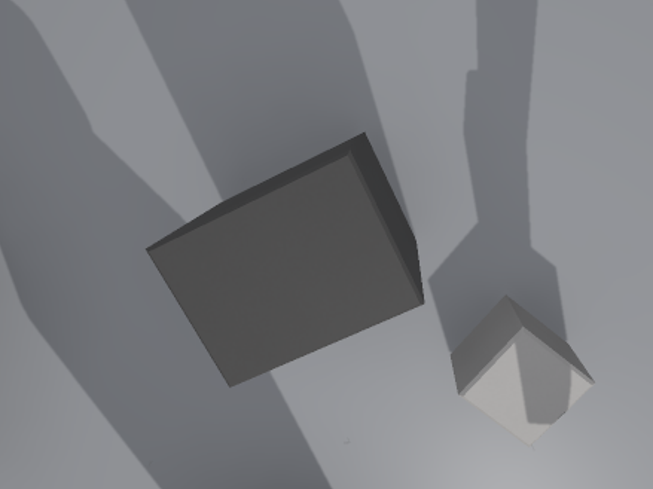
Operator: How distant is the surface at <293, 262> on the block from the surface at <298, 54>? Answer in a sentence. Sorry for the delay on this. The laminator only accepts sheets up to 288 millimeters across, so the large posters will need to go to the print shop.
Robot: A string stretched from the surface at <293, 262> on the block to the surface at <298, 54> would measure 64 millimeters.
